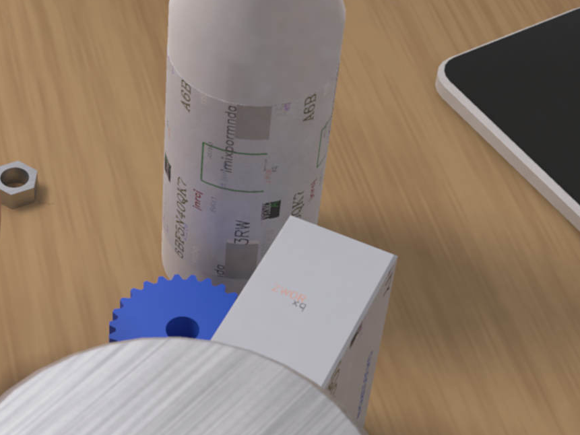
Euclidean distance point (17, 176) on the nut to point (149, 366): 24.5 cm
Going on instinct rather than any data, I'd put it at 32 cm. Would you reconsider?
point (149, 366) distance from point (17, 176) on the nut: 24.5 cm
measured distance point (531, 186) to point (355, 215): 6 cm
